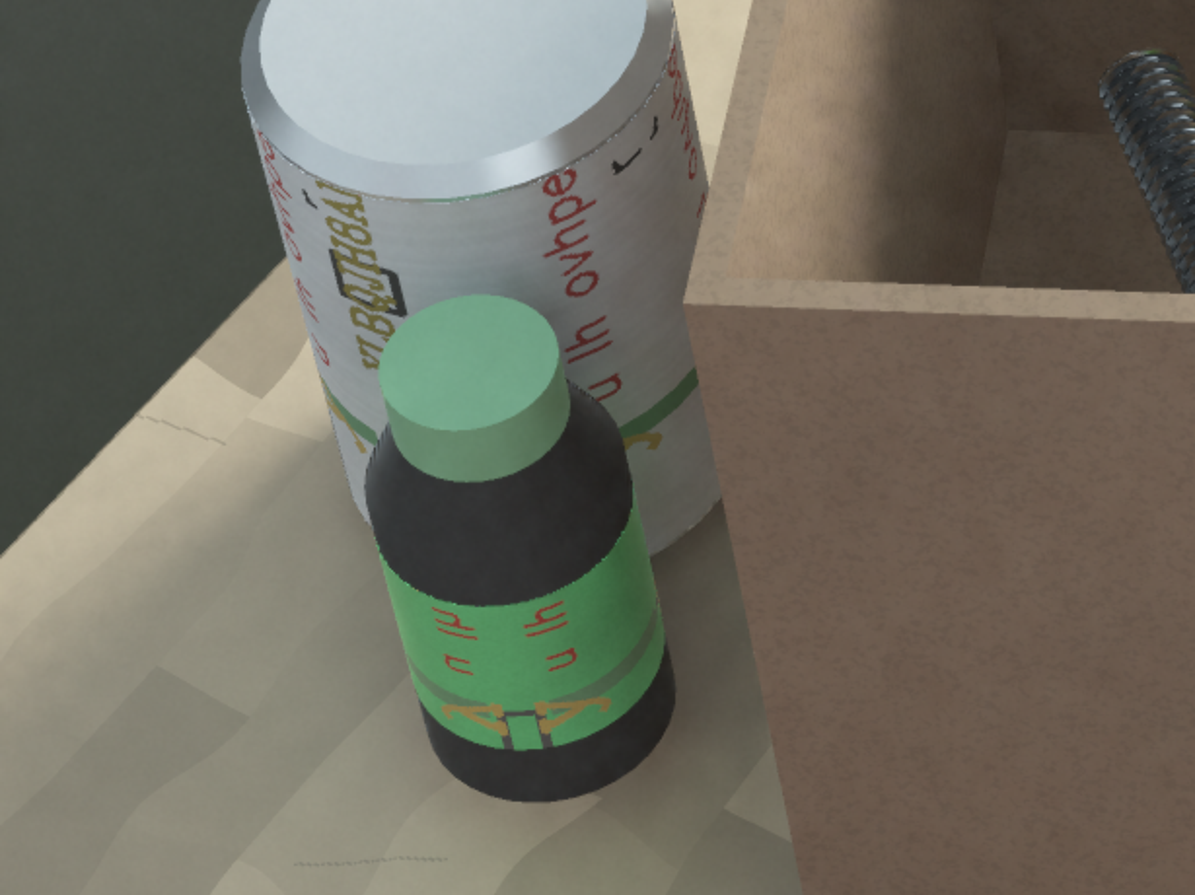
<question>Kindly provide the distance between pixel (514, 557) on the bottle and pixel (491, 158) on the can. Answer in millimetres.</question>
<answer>Approx. 66 millimeters.</answer>
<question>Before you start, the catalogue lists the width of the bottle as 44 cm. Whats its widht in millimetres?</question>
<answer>That 44 cm doesn't fit this picture. I'd estimate 44 millimeters.</answer>
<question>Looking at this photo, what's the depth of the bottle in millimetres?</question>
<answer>Approx. 1082 millimeters.</answer>
